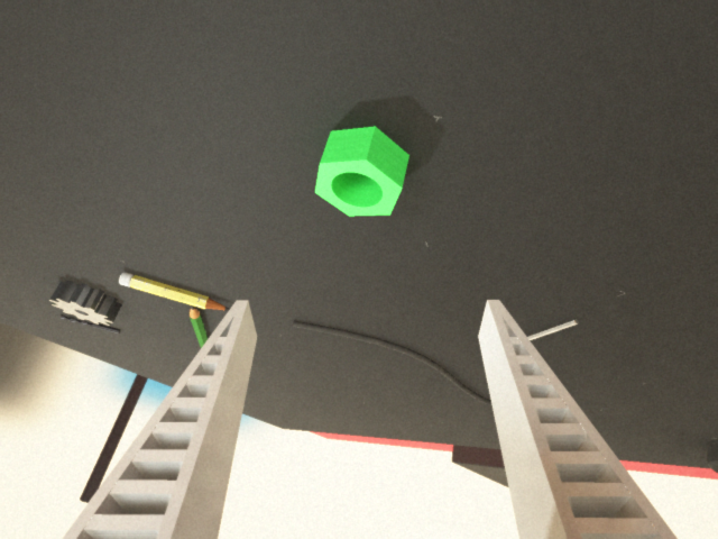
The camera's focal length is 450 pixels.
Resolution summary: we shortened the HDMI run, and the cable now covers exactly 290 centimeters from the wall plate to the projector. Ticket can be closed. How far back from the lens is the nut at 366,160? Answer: It's 16.1 centimeters away.
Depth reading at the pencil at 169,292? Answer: It's about 35.7 centimeters away.
